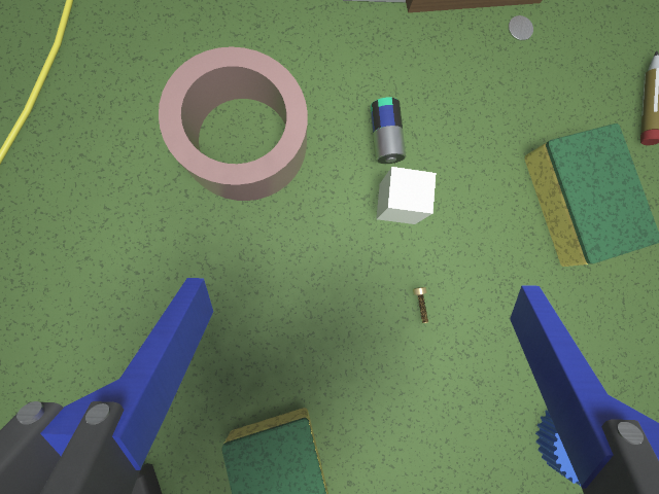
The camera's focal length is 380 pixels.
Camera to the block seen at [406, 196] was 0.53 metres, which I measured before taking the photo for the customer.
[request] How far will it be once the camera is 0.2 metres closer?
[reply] 0.33 metres
